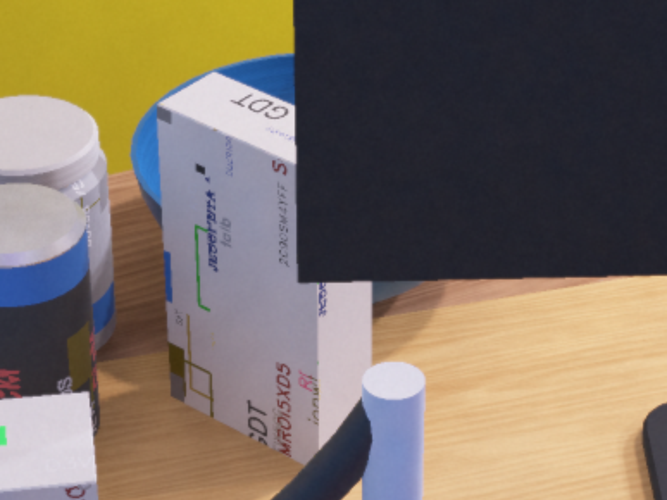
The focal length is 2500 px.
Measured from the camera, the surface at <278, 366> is 46 inches away.
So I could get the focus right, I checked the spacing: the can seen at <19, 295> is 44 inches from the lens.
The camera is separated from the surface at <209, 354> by 47 inches.
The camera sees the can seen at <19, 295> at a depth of 44 inches.
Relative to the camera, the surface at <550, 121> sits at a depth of 40 inches.
